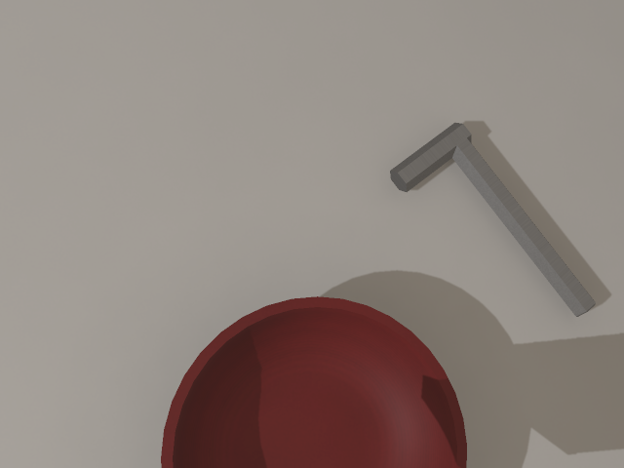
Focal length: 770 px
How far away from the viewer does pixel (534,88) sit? Around 0.273m.
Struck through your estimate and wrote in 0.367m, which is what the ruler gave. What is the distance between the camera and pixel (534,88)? 0.367m.
